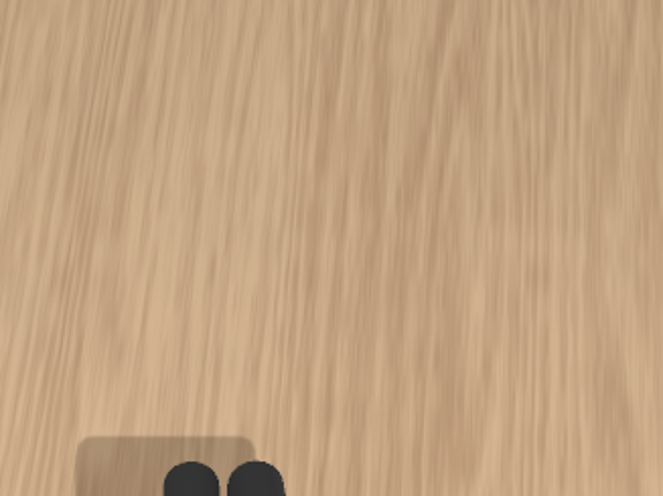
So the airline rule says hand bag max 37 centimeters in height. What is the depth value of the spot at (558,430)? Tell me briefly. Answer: Somewhere near 37 centimeters.
